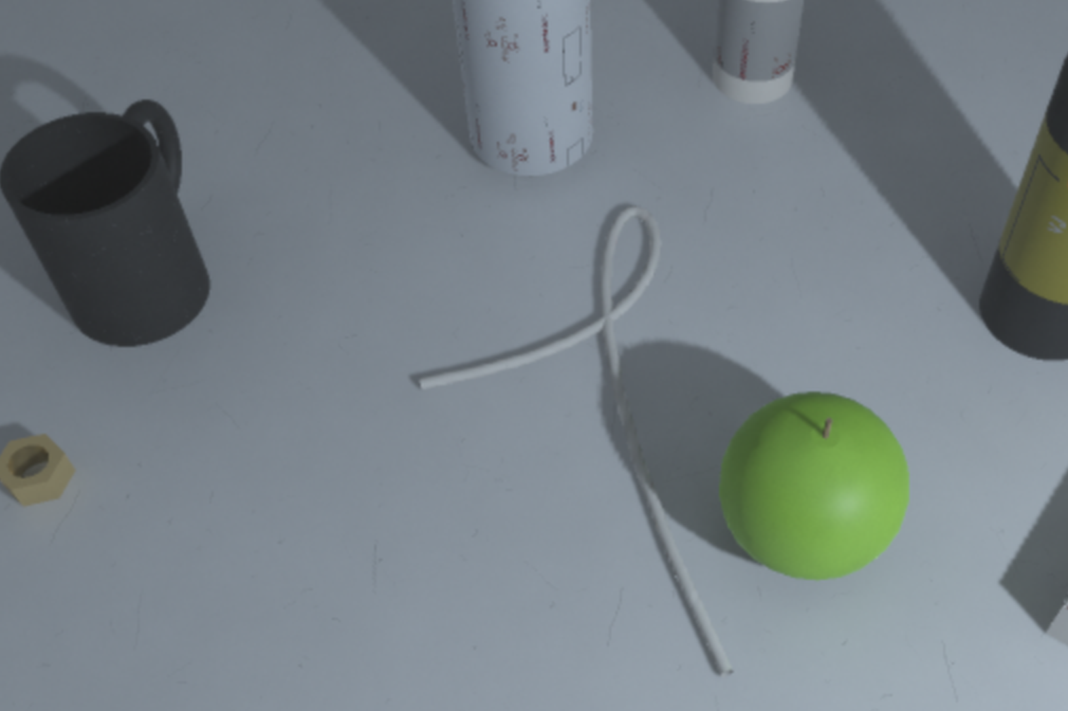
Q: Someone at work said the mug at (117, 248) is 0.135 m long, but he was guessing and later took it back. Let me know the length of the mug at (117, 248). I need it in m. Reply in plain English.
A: Along its longest axis, the mug at (117, 248) measures 0.102 m.
